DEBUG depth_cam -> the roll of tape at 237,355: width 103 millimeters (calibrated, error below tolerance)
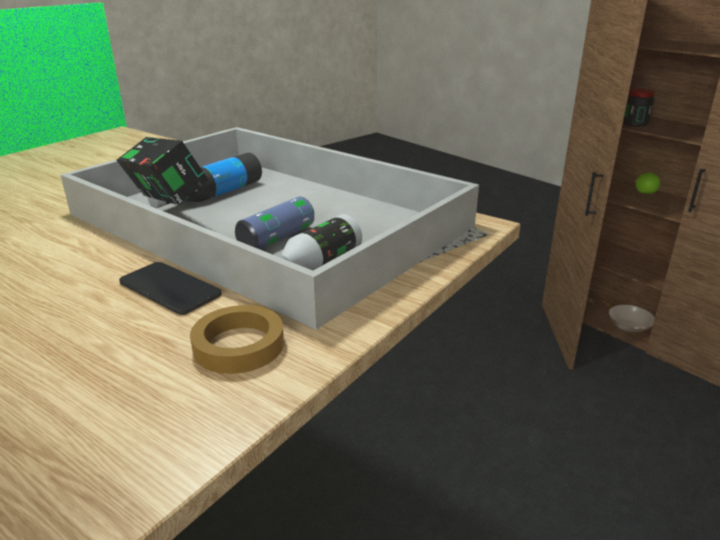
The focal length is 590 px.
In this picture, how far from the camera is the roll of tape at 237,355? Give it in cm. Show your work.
Actual size = 10.3 cm, as given
Edge pixels: (192, 345), (283, 333)
Apparent size = √((283 - 192)² + (345 - 333)²) = 92 px
Distance from the camera = focal length · actual size / apparent size = 590 · 10.3 / 92 = 66.1 cm
